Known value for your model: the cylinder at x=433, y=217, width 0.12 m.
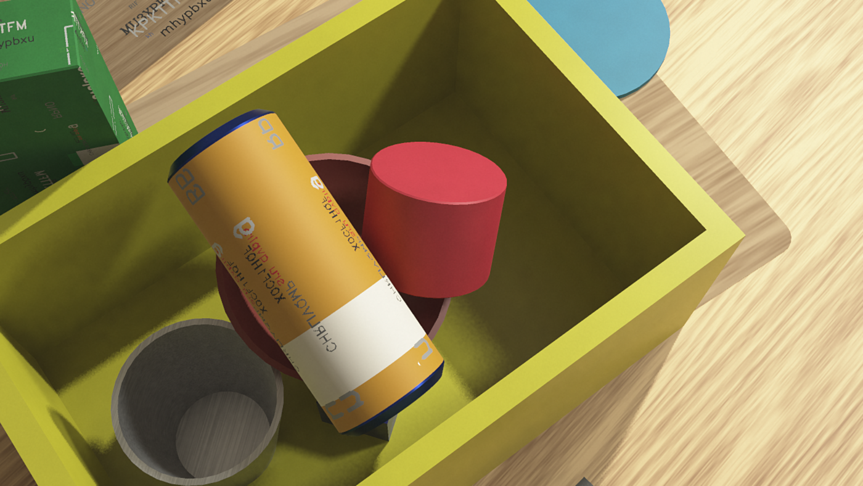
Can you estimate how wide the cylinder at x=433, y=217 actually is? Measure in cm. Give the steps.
True size ≈ 12.0 cm (your figure)
Answer: 12.0 cm
